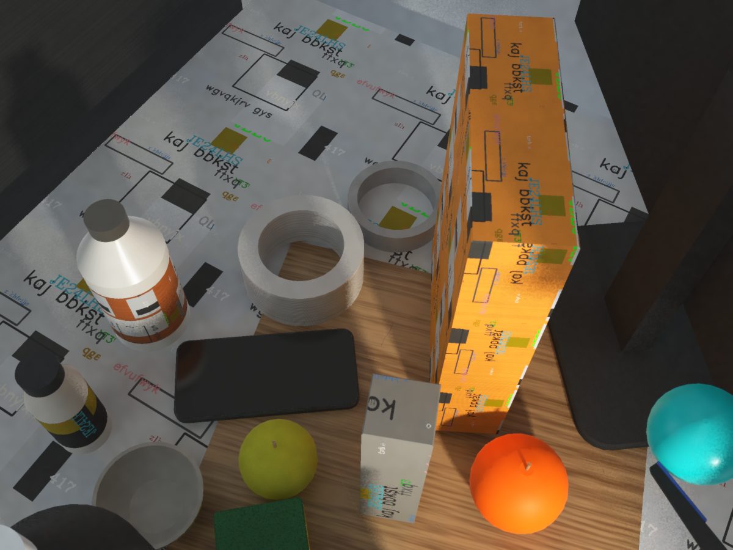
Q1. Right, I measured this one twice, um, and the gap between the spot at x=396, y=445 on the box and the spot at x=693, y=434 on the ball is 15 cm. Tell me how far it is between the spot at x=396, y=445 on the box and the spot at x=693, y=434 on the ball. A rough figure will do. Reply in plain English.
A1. As the crow flies, the spot at x=396, y=445 on the box to the spot at x=693, y=434 on the ball is 15 cm.

